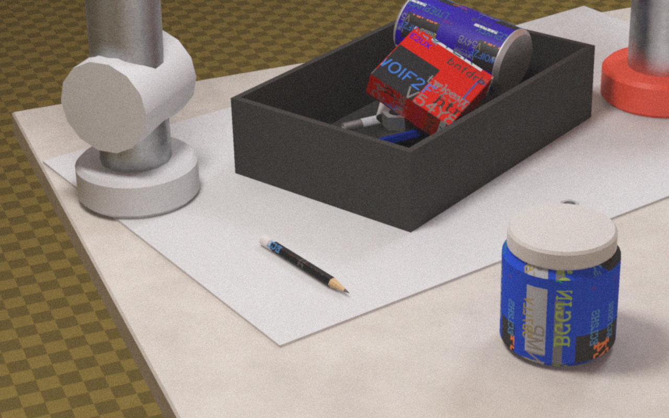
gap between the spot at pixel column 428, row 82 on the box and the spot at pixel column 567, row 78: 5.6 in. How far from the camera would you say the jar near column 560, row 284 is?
37.8 in
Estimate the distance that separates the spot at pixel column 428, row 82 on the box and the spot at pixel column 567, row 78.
5.6 in
